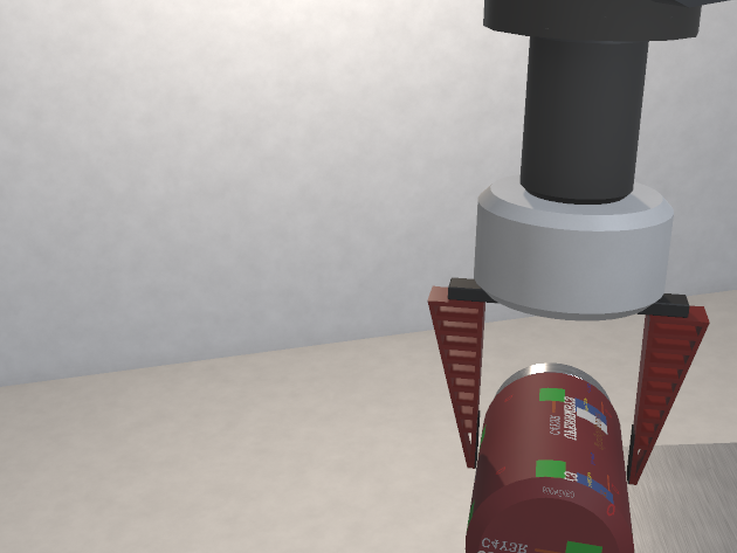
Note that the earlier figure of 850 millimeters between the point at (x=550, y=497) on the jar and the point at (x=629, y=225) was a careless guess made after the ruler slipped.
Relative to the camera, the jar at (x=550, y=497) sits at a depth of 419 millimeters.
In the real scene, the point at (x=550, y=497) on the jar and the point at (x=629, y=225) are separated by 113 millimeters, point to point.
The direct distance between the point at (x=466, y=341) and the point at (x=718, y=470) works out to 608 millimeters.
